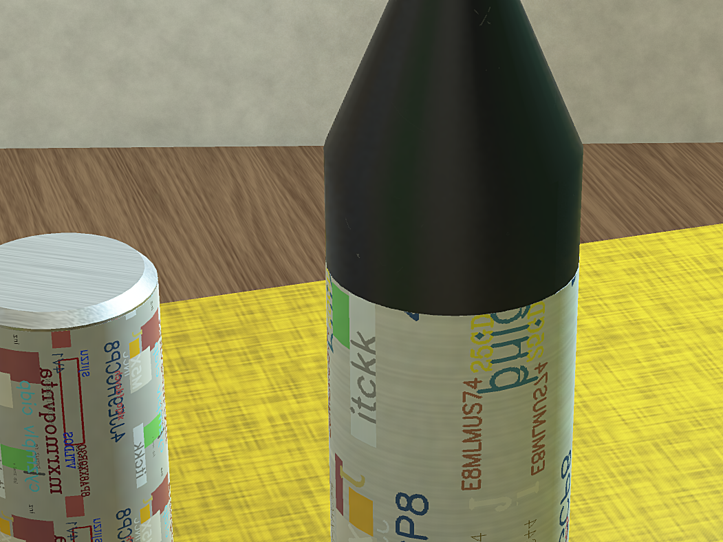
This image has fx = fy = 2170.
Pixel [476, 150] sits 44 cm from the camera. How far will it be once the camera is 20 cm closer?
That would be 24 cm.
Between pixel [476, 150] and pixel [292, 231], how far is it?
I get 164.5 cm.
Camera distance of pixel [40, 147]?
It's 227.1 cm away.
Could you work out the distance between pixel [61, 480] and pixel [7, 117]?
It comes to 177.6 cm.
